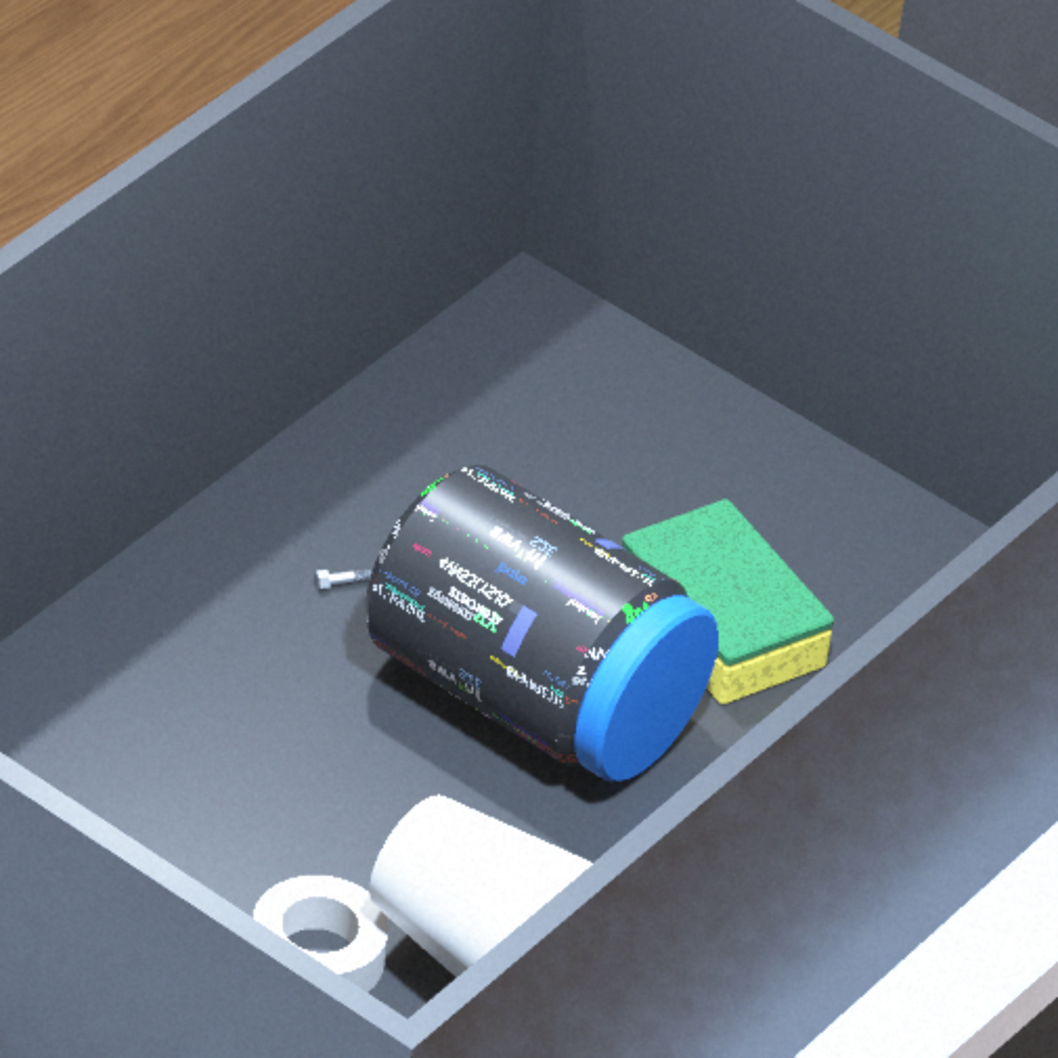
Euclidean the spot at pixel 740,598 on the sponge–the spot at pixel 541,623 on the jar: 13 centimeters
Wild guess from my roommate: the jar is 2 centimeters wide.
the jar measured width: 9 centimeters
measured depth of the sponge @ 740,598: 310 centimeters
